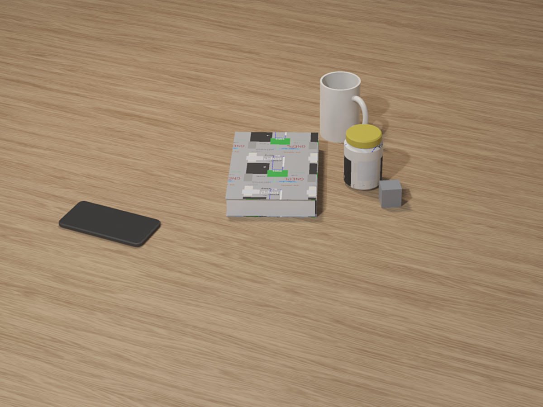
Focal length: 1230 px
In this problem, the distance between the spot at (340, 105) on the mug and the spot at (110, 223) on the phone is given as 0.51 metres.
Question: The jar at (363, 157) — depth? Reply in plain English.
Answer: That's 2.22 metres.

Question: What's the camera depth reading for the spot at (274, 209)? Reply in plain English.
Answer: 2.19 metres from the camera.

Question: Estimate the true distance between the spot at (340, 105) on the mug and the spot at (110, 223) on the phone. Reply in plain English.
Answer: According to the information above, 0.51 metres.

